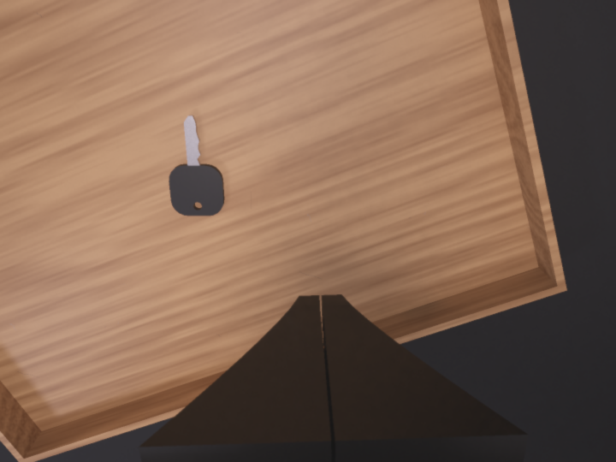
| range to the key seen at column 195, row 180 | 227 mm. |
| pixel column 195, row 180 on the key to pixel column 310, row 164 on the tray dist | 55 mm. |
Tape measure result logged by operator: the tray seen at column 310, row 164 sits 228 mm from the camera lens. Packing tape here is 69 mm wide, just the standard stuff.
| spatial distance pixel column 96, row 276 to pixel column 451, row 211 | 185 mm. |
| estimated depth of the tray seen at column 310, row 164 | 228 mm. |
